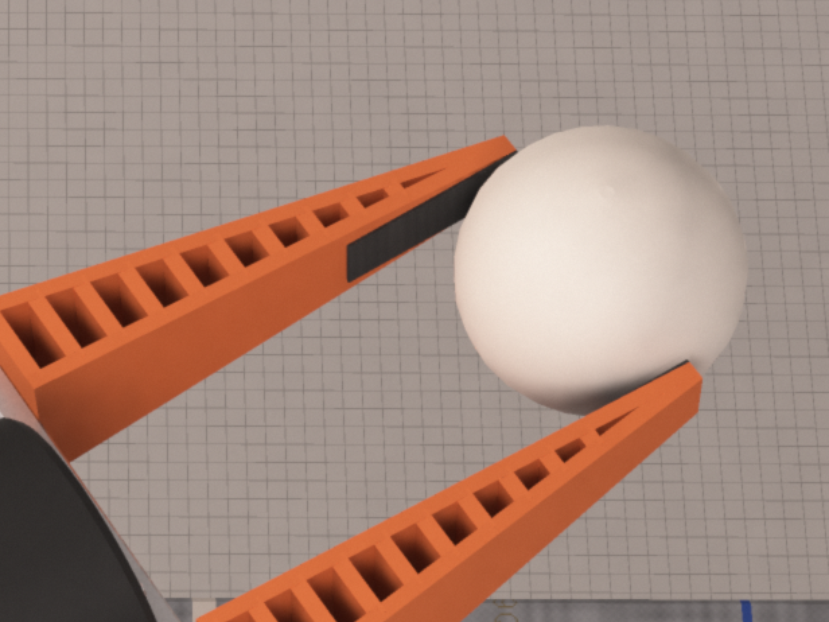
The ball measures 5.5 cm across.
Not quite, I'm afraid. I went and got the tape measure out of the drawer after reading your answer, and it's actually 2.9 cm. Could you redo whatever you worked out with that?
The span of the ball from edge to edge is 2.9 cm.
